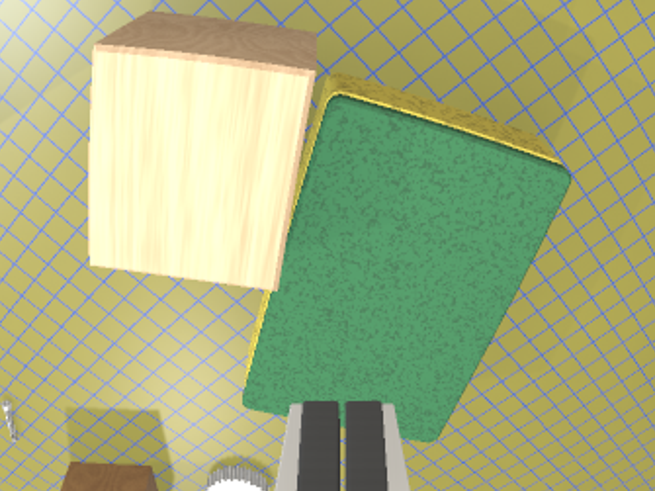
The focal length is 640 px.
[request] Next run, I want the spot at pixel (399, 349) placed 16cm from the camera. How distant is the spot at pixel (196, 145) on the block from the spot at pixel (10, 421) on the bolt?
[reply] roughly 19cm
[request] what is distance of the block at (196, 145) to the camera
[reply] 15cm from the camera.
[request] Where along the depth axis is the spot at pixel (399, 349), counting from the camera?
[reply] Depth: 20cm.
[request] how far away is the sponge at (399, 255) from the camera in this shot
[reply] Roughly 19cm from the viewpoint.
